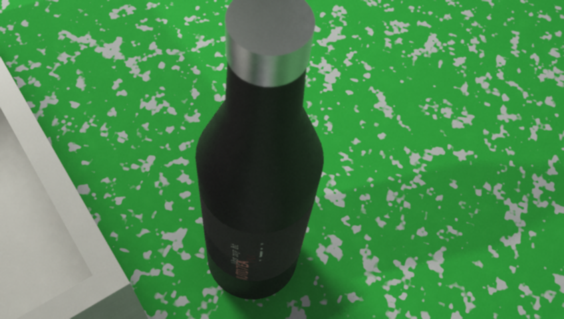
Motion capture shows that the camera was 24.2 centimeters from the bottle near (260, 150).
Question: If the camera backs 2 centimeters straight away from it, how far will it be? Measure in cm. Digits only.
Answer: 26.2

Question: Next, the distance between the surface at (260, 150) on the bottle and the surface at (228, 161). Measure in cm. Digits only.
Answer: 1.8

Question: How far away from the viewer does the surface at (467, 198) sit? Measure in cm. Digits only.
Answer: 43.4

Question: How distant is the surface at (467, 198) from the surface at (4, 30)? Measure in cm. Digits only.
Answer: 37.9

